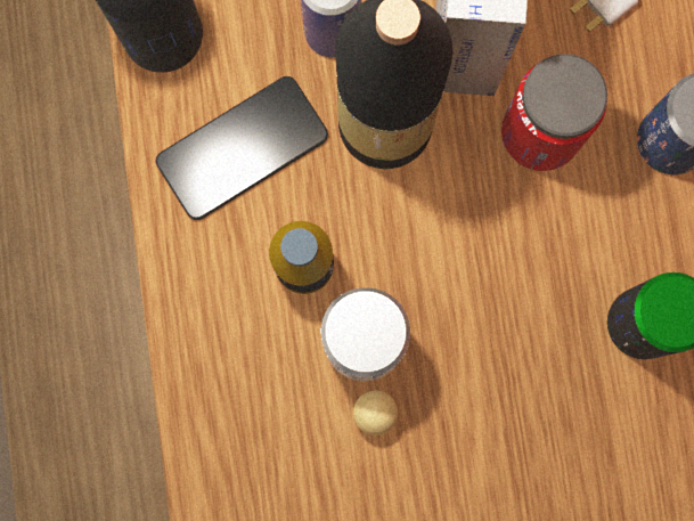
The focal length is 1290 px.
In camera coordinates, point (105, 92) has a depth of 73.3 in.
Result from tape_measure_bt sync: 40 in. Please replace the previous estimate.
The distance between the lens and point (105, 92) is 40 in.
